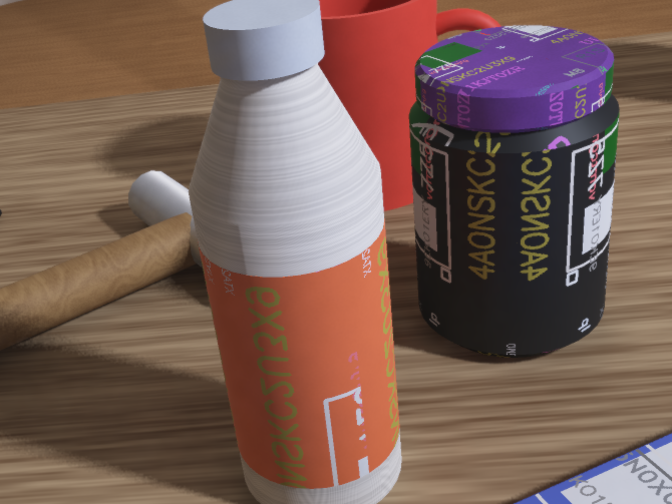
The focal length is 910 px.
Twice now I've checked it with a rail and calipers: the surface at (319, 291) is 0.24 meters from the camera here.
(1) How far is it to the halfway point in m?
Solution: 0.12 meters
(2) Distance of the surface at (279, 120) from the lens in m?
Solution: 0.23 meters
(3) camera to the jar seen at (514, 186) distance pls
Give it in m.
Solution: 0.3 meters
